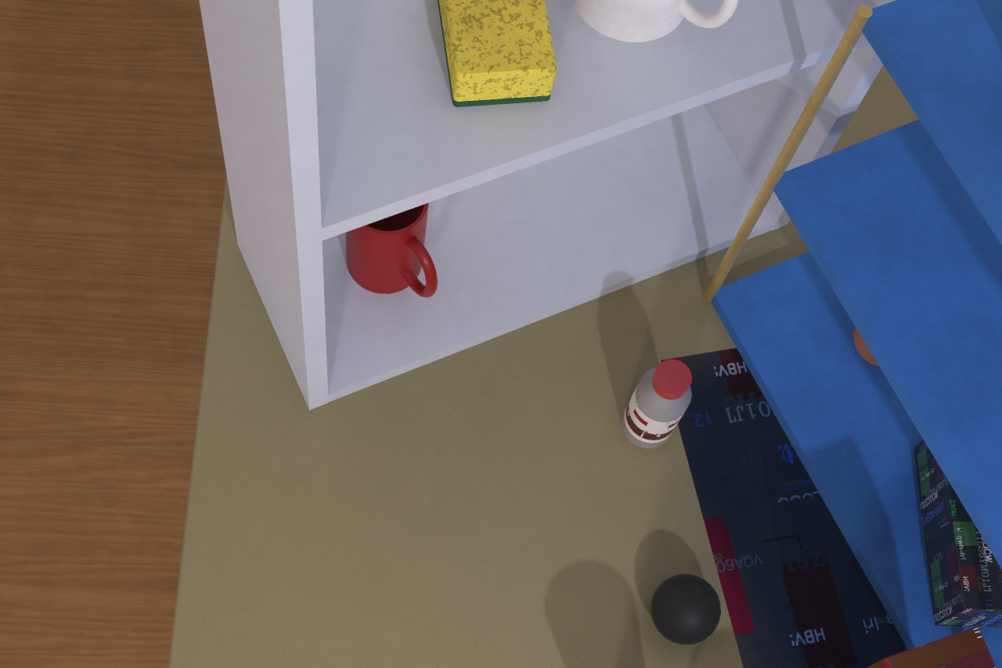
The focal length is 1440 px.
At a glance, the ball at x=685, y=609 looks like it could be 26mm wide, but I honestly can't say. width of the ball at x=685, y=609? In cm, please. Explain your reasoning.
Distance from the camera ≈ 114.6 cm
Endpoints: (650, 609), (720, 609)
Size in the image = 720 − 650 = 70 px
True size = distance from the camera × size in the image ÷ focal length = 114.6 × 70 ÷ 1440 = 5.6 cm
